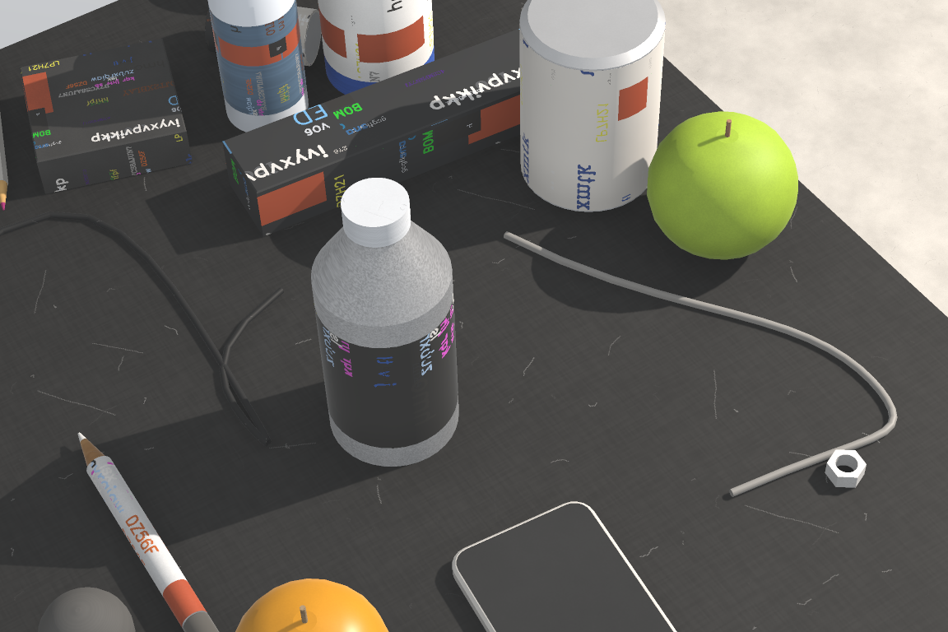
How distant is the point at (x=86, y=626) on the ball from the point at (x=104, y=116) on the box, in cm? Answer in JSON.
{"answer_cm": 34}
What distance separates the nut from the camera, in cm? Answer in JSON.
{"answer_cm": 90.8}
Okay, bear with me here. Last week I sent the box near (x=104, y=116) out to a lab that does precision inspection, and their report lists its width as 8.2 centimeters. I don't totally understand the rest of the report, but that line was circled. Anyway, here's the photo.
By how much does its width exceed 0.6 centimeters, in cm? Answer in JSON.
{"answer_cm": 7.6}
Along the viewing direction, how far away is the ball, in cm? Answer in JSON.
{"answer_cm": 81.9}
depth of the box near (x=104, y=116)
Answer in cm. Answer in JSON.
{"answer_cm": 104.9}
